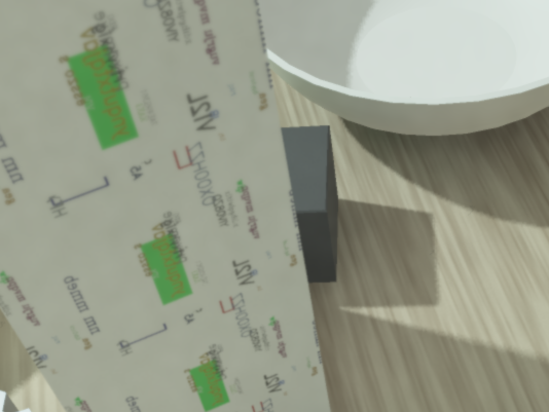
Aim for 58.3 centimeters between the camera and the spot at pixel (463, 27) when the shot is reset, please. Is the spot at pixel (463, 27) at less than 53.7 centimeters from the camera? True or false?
True
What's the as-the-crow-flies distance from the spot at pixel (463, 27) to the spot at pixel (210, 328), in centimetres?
24.4
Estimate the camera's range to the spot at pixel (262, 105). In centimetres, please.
18.8
